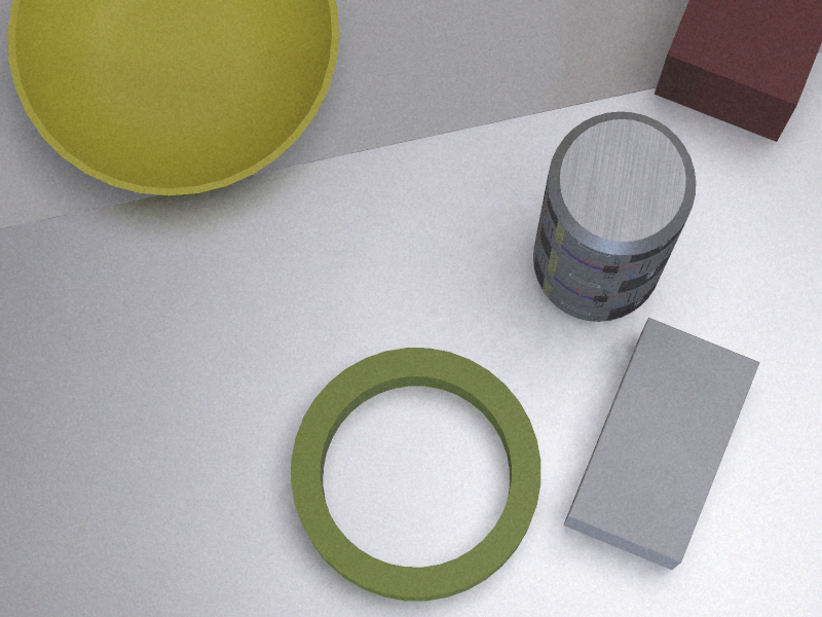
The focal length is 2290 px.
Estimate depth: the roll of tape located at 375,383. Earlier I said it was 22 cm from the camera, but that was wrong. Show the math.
Physical size: about 9.9 cm
Opposite edges: (291, 474), (540, 474)
Size in the image = 540 - 291 = 249 px
Distance from the camera = focal length * physical size / size in the image = 2290 * 9.9 / 249 = 91.0 cm
